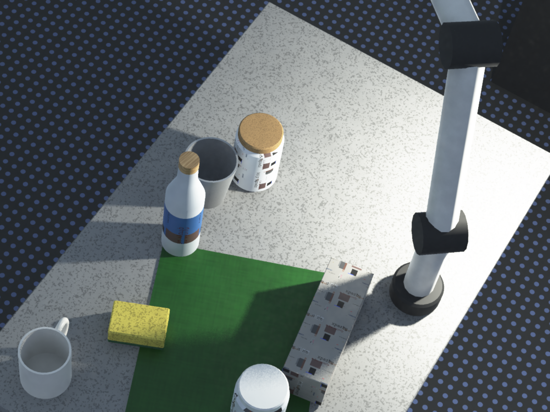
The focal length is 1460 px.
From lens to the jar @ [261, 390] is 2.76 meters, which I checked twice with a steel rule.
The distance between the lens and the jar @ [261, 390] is 2.76 meters.
